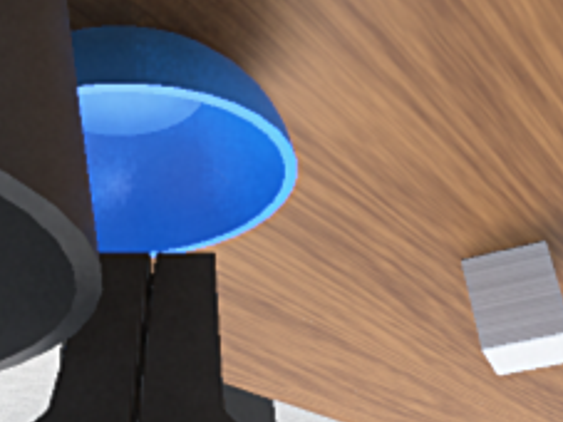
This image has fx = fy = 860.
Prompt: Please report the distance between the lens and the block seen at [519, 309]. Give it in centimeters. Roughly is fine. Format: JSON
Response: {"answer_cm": 36}

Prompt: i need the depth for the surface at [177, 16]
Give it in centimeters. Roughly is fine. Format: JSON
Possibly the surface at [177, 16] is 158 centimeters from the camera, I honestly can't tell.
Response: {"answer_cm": 21}

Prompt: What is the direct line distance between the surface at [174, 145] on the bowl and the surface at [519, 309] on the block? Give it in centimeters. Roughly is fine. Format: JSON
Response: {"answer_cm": 18}

